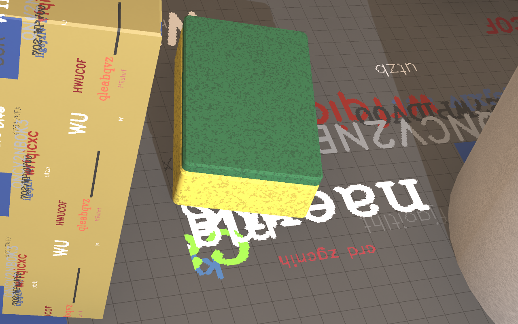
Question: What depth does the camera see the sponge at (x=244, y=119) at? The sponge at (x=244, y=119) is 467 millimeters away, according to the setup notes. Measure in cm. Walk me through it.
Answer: Depth = 46.7 cm (as stated)
Answer: 46.7 cm
